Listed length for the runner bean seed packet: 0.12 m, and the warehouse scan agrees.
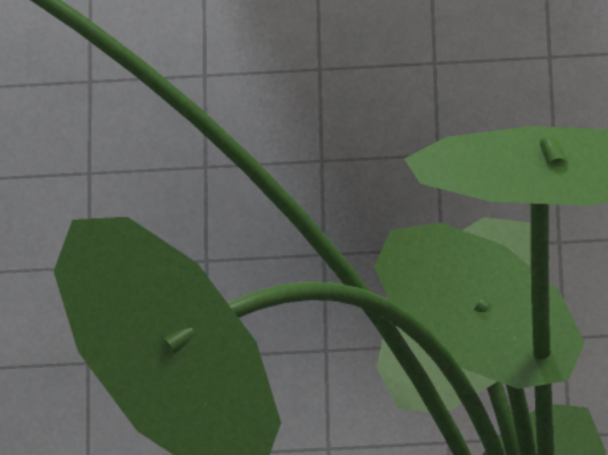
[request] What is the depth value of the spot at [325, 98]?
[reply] 1.81 m
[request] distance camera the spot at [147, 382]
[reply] 1.29 m
